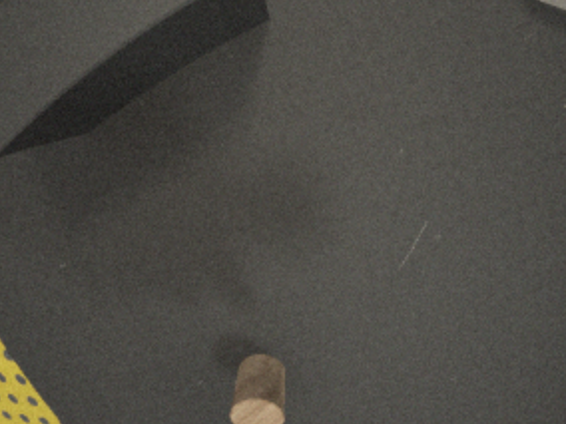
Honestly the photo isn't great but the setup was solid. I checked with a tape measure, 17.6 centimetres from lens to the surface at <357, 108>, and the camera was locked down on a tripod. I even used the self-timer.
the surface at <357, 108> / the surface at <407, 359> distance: 15.1 centimetres
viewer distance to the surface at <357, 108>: 17.6 centimetres
